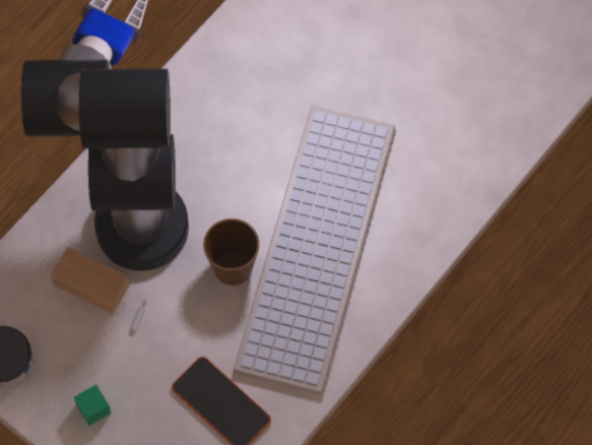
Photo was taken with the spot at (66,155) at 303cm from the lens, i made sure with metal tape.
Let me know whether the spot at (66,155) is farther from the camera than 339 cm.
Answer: no
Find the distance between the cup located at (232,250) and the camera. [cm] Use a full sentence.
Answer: Measured from the camera, the cup located at (232,250) is 226 cm away.
